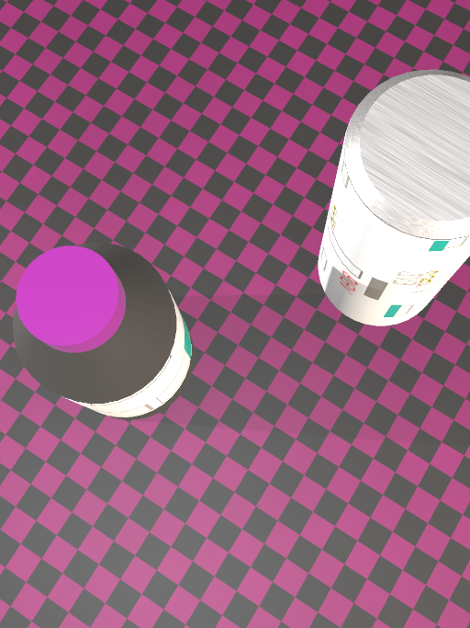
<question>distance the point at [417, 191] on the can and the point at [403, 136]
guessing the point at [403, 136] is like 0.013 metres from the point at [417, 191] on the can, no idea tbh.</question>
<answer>0.017 metres</answer>
